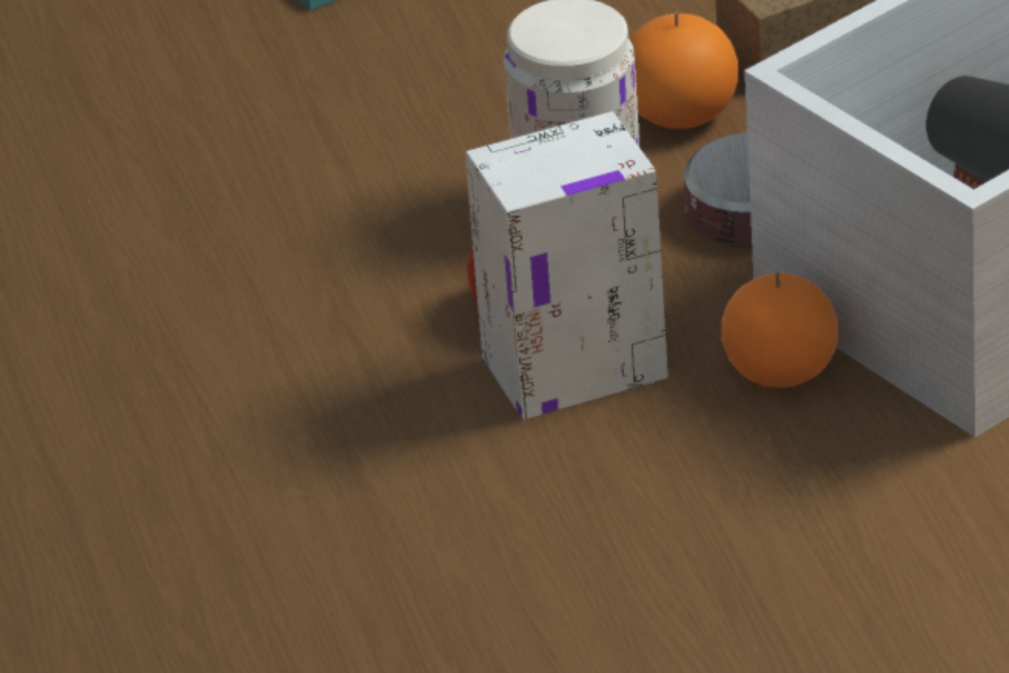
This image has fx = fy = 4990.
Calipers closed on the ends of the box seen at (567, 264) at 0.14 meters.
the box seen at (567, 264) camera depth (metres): 2.42
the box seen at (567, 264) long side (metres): 0.14
